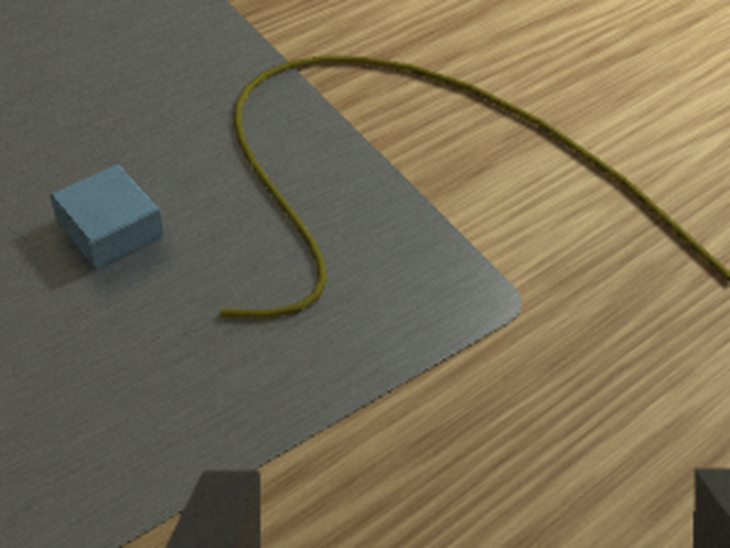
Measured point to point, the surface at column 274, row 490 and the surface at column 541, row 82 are 24 cm apart.
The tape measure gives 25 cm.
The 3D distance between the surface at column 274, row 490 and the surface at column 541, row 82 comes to 25 cm.
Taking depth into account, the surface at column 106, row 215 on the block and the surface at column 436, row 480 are 17 cm apart.
